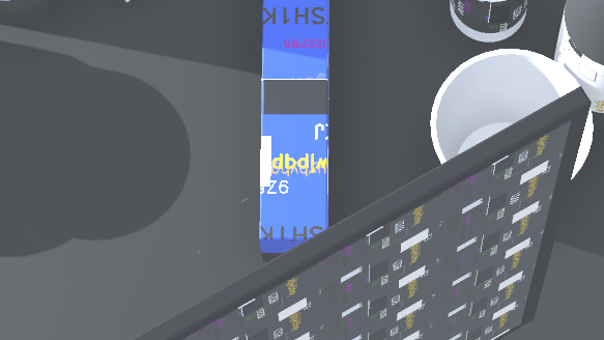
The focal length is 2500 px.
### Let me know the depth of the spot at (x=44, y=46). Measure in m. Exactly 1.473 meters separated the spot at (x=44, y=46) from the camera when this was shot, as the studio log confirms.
1.473 meters

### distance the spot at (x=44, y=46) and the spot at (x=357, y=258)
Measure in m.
0.523 meters

